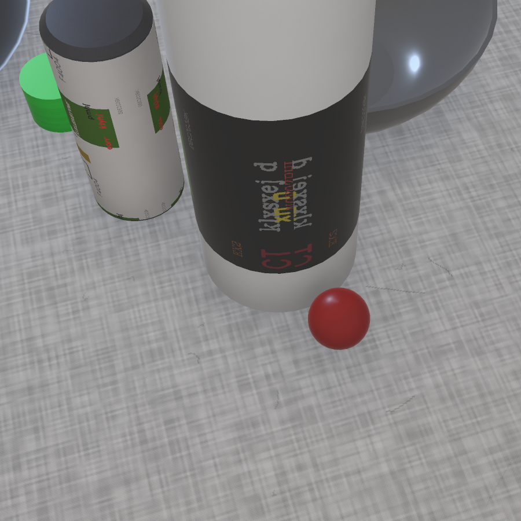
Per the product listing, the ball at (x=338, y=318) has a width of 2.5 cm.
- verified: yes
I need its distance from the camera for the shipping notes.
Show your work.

Physical size ≈ 2.5 cm (as stated)
Endpoints: (308, 318), (369, 318)
Apparent size = 369 − 308 = 61 px
Focal length ≈ 890 px
Distance from the camera = focal length × physical size ÷ apparent size = 890 × 2.5 ÷ 61 = 36.5 cm
